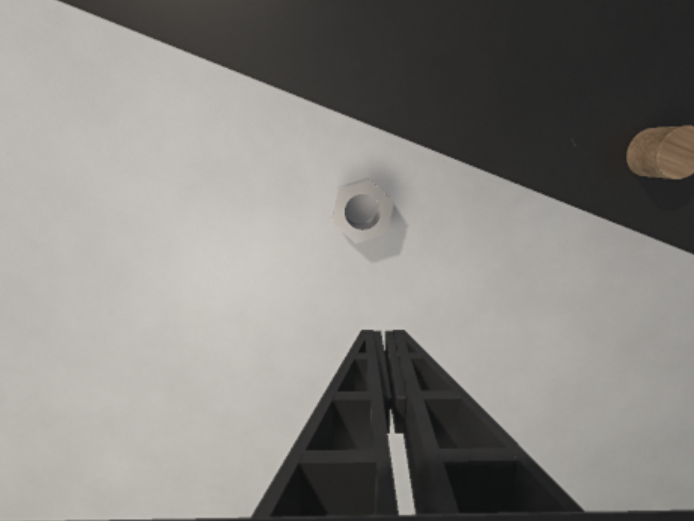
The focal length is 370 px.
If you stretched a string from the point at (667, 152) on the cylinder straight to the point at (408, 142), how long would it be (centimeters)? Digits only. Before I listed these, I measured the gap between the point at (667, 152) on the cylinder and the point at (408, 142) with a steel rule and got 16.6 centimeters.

16.6

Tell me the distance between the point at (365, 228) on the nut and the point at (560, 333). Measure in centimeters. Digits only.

18.6

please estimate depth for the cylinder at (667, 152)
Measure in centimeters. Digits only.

22.7

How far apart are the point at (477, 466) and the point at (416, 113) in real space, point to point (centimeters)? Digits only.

22

